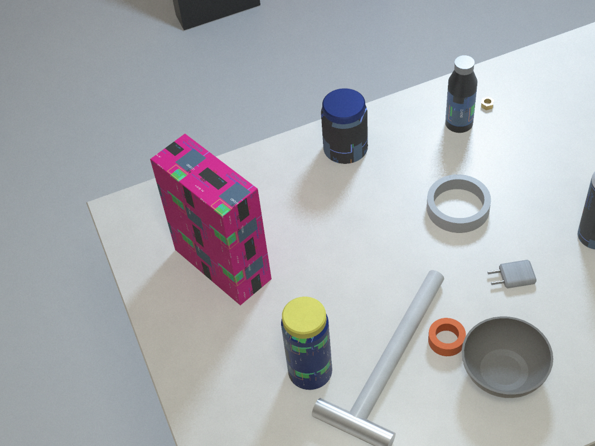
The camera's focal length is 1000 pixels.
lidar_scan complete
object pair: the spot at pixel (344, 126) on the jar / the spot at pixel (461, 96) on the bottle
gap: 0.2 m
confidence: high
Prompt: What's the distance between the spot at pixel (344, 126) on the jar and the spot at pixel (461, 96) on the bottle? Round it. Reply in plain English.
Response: As the crow flies, the spot at pixel (344, 126) on the jar to the spot at pixel (461, 96) on the bottle is 0.2 m.

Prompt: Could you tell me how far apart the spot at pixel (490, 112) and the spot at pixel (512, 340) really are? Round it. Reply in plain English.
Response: The spot at pixel (490, 112) and the spot at pixel (512, 340) are 0.5 m apart.

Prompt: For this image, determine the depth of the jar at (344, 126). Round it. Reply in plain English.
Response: The camera sees the jar at (344, 126) at a depth of 1.6 m.

